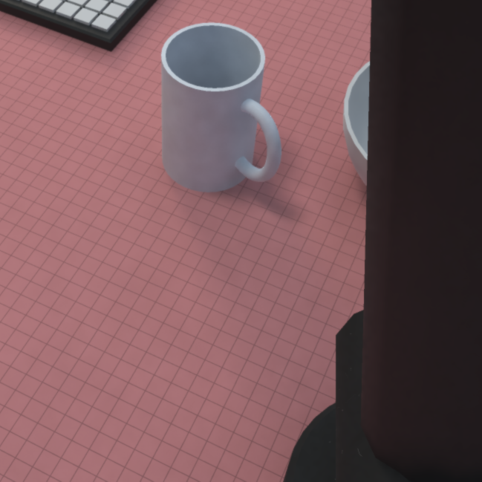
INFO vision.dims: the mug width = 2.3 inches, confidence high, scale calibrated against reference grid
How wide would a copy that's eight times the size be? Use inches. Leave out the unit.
18.4
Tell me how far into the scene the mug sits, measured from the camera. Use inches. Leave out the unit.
17.1
